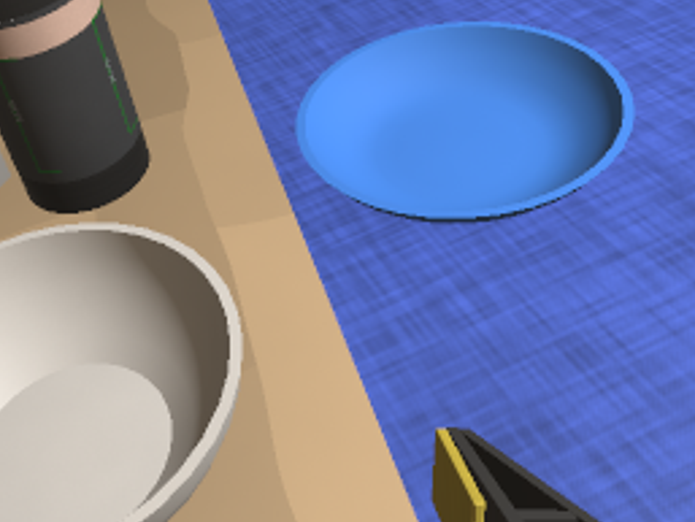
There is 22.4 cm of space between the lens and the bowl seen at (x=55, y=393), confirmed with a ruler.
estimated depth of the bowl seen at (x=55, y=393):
22.4 cm
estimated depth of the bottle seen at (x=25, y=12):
22.7 cm
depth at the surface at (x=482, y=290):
24 cm
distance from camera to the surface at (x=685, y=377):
21.7 cm
